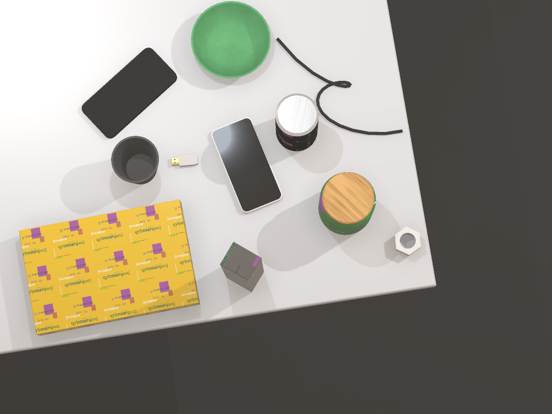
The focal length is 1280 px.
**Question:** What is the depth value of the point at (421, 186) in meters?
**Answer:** It's 2.69 metres away.

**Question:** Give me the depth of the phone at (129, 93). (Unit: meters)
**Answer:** About 2.04 metres.

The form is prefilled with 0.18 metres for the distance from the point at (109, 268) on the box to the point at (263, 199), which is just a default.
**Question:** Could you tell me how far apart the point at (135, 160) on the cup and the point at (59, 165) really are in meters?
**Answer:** 0.12 metres or so.

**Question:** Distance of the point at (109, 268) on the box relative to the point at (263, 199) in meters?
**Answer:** Just about 0.26 metres.

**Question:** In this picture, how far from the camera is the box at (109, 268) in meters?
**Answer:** Somewhere near 1.97 metres.

